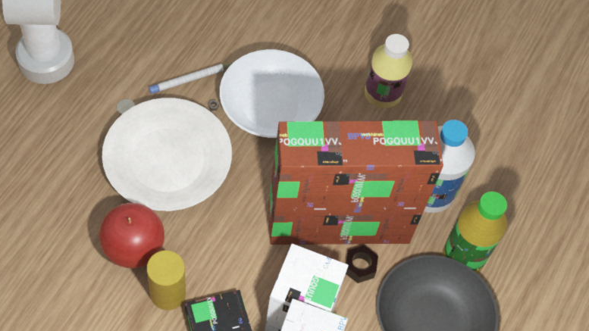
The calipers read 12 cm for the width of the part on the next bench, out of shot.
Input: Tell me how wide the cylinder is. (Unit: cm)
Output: approximately 4.4 cm
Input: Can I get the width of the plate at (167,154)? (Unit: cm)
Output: approximately 17 cm
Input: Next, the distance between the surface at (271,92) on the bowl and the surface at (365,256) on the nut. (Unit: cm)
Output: approximately 27.4 cm
